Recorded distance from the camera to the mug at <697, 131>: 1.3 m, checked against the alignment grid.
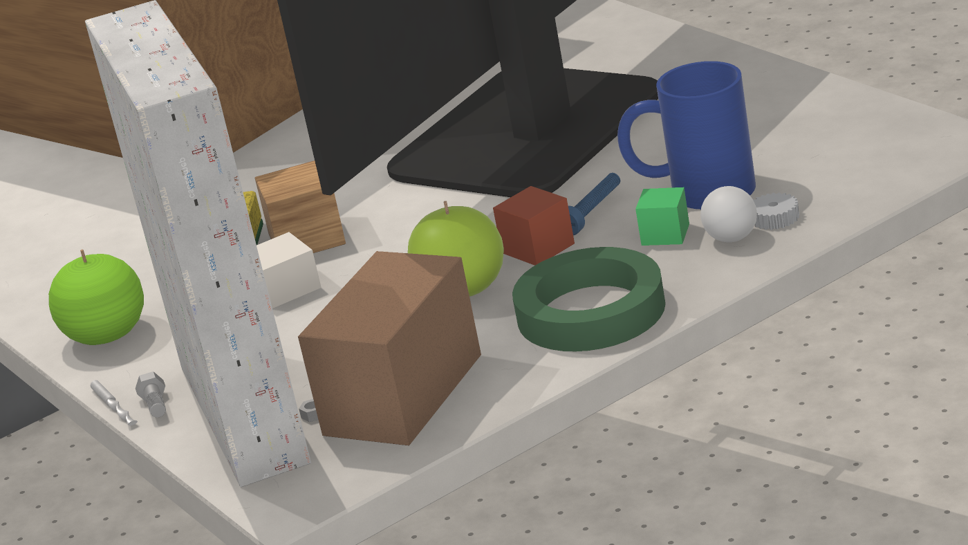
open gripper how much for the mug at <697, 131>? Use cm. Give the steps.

Distance from the camera = 130.0 cm (your figure)
Opposite edges: (619, 146), (748, 129)
Apparent span = sqrt((748 - 619)^2 + (146 - 129)^2) = 130 px
Focal length: about 2250 px
Physical span = distance from the camera * apparent span / focal length = 130.0 * 130 / 2250 = 7.5 cm
